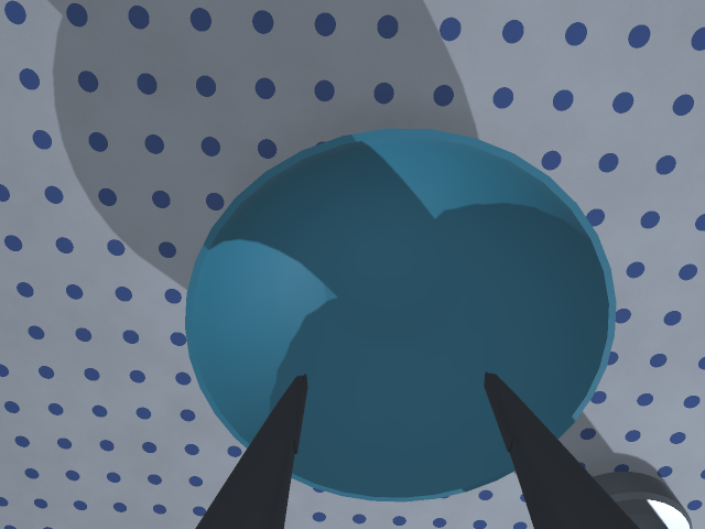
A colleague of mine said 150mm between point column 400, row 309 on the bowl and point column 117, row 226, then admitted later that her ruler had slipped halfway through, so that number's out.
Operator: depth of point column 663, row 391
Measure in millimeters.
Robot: Somewhere near 301mm.
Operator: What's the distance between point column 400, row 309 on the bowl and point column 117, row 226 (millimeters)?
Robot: About 168mm, straight-line.
